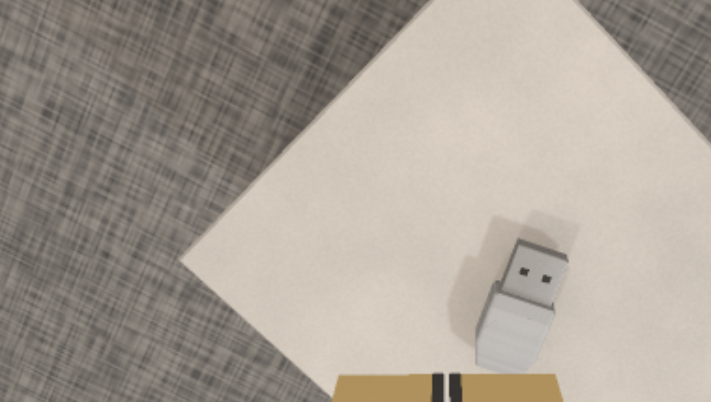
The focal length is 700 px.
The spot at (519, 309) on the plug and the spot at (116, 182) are 0.166 m apart.
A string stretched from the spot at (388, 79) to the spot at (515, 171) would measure 0.035 m.
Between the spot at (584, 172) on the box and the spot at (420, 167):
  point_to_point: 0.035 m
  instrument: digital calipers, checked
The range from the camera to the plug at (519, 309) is 0.147 m.
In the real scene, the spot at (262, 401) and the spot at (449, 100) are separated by 0.164 m, point to point.
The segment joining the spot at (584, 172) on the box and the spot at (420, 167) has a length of 0.035 m.
